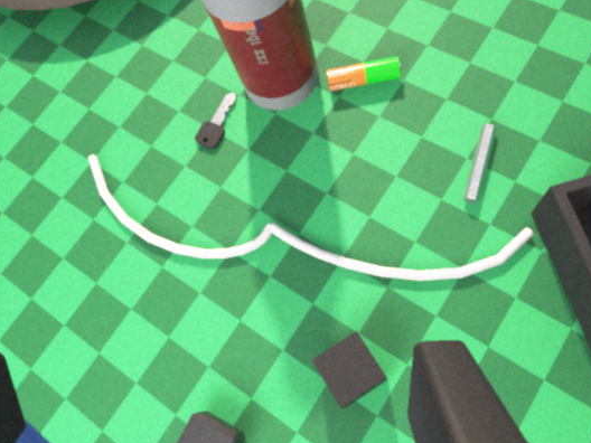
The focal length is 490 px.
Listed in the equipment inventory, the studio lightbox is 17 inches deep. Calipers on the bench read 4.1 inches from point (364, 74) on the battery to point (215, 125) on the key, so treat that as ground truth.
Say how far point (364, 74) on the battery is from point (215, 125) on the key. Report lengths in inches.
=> The Euclidean distance from point (364, 74) on the battery to point (215, 125) on the key measures 4.1 inches.
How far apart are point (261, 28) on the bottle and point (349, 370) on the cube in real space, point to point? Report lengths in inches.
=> Going straight from point (261, 28) on the bottle to point (349, 370) on the cube covers 7.2 inches.
